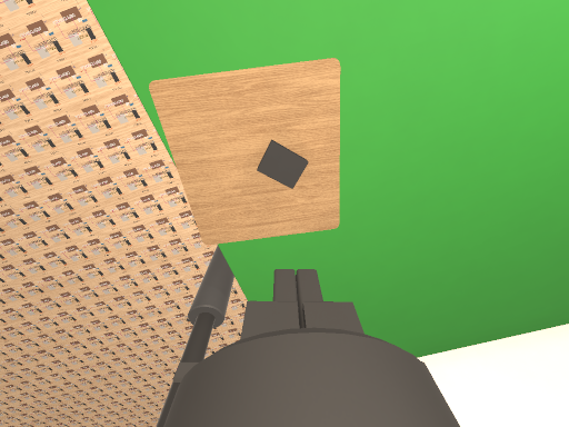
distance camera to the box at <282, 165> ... 33.8 centimetres
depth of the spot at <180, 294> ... 164 centimetres
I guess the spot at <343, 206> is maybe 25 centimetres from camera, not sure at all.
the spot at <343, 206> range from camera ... 41.1 centimetres
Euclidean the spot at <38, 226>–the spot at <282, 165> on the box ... 190 centimetres
